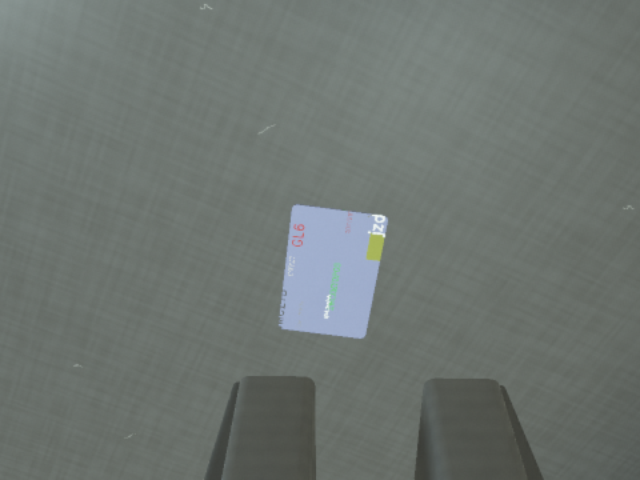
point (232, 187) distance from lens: 36.5 cm
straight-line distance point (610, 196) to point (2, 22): 32.6 cm
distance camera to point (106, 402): 44.6 cm
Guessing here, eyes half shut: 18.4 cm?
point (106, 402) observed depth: 44.6 cm
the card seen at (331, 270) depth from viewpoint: 38.7 cm
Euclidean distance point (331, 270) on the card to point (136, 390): 16.1 cm
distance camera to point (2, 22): 32.7 cm
